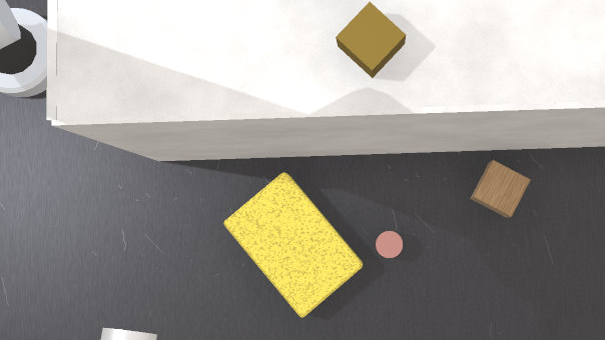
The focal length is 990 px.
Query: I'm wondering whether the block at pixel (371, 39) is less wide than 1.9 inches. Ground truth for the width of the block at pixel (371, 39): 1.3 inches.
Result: yes
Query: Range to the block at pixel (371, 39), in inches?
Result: 23.6 inches
